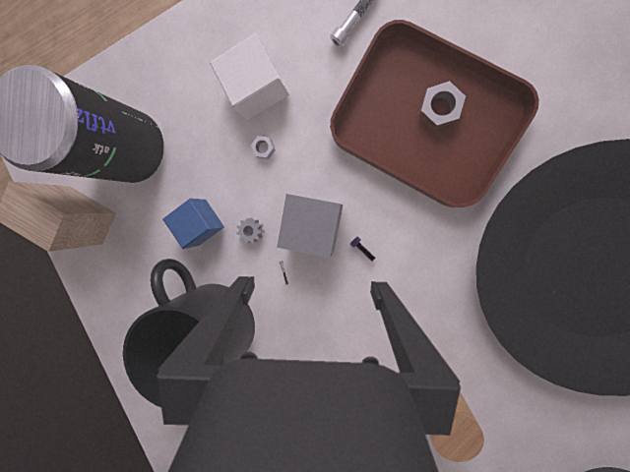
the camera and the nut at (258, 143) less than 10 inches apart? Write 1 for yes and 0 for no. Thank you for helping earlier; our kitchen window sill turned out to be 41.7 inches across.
0
